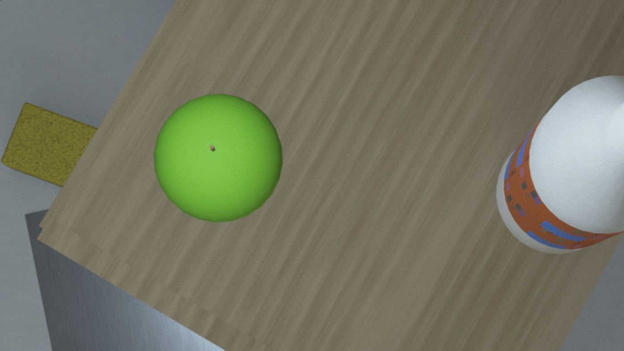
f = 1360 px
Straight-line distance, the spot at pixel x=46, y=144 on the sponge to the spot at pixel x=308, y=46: 0.501 m.
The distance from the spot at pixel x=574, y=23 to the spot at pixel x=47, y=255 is 0.647 m.
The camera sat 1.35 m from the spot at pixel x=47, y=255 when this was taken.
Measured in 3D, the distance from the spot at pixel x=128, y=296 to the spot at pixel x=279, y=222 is 0.504 m.
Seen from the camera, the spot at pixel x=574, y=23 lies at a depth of 0.886 m.
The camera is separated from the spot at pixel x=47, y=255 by 1.35 m.
